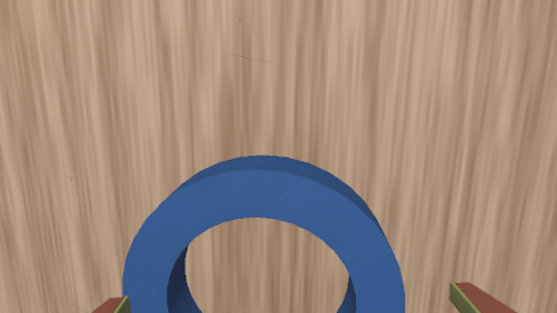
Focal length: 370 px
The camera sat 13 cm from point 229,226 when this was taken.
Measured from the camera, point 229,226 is 13 cm away.
